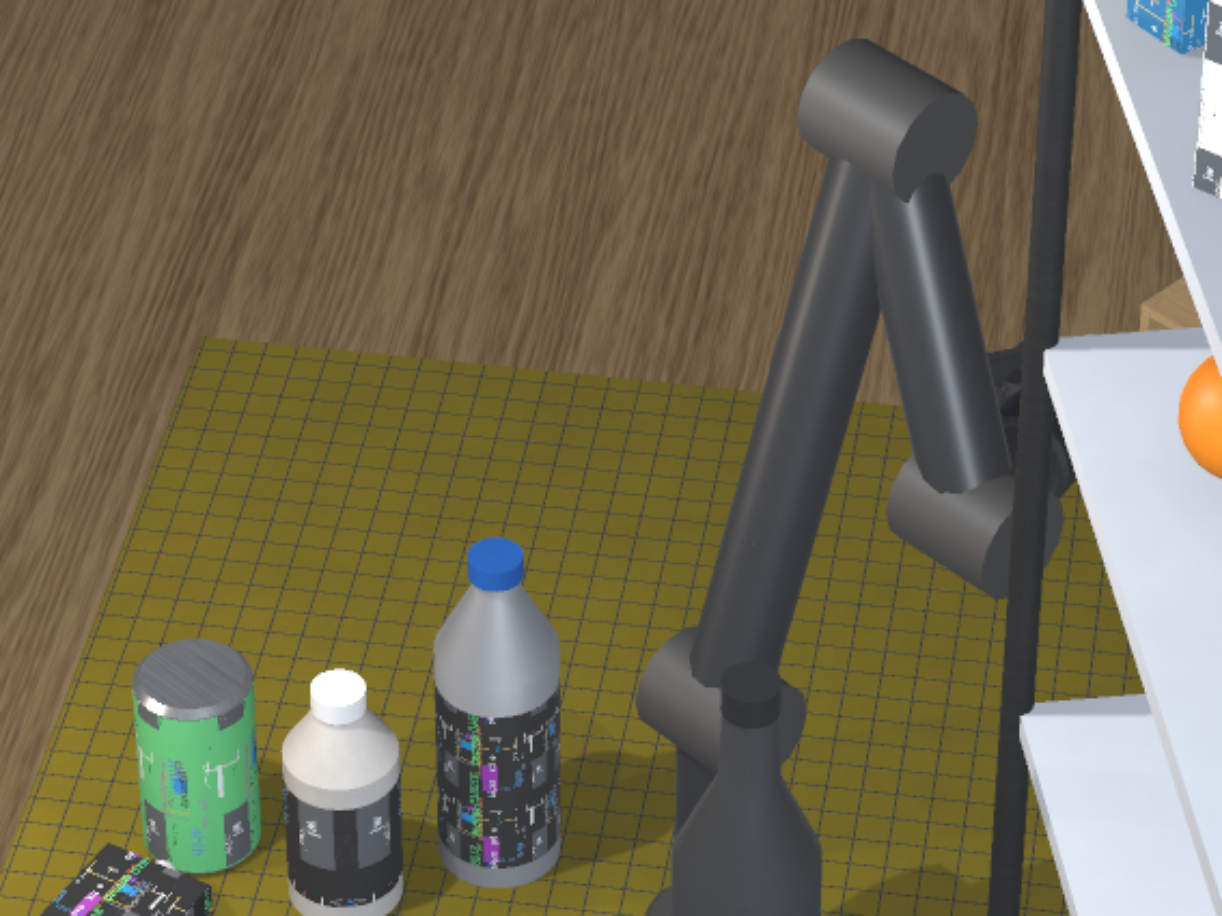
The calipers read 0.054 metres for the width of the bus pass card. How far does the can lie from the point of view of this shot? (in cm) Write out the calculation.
Actual span ≈ 6.3 cm
Opposite edges: (138, 759), (254, 753)
Span in the image = √((254 - 138)² + (759 - 753)²) = 116 px
Focal length ≈ 4910 px
Distance from the camera = focal length × actual span / span in the image = 4910 × 6.3 / 116 = 266.7 cm
